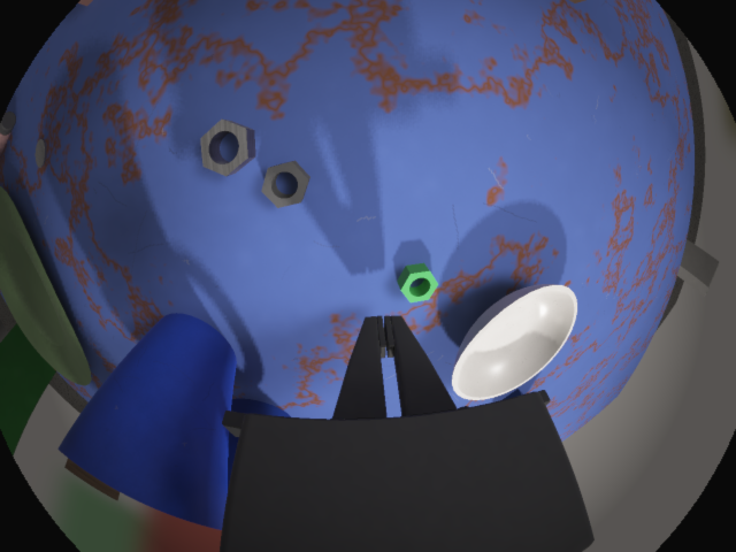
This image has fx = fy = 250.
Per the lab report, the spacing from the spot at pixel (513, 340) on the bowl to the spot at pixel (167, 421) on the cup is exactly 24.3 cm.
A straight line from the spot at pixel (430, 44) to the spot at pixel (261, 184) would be 10.9 cm long.
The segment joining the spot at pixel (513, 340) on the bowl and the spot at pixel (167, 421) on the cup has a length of 24.3 cm.
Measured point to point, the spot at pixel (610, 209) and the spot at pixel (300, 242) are 25 cm apart.
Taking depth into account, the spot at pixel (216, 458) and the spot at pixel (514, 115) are 24 cm apart.
